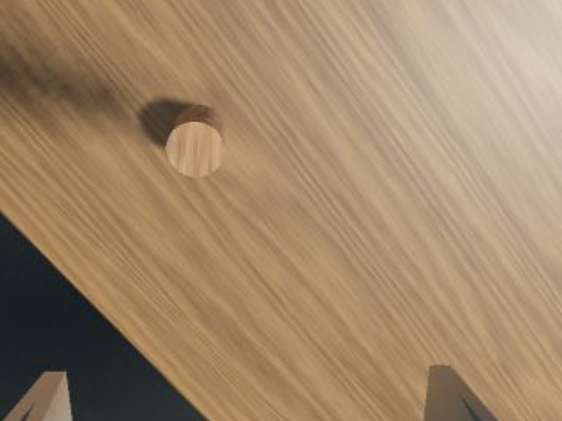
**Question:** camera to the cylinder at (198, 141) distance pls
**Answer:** 22.8 centimeters

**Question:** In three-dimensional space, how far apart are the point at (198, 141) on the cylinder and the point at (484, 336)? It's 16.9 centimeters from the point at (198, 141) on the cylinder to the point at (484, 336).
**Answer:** 16.9 centimeters

